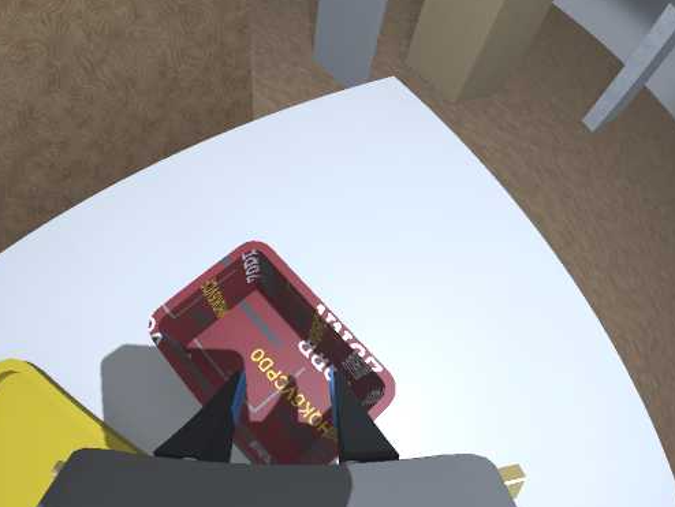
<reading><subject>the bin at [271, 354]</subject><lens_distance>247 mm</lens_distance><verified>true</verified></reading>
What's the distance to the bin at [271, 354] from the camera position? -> From what you told me, 247 mm.
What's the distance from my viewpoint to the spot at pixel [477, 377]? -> Depth: 265 mm.
